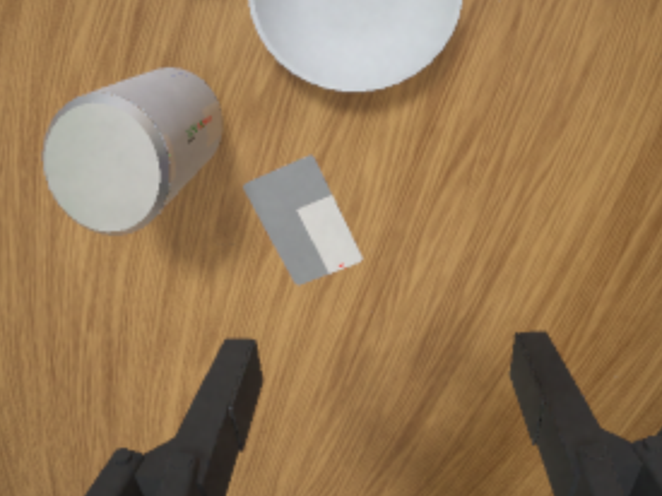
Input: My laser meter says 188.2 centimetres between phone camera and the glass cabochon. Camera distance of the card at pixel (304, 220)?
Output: around 35.9 centimetres
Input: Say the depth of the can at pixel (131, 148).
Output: around 22.9 centimetres
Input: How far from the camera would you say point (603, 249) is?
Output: around 35.7 centimetres
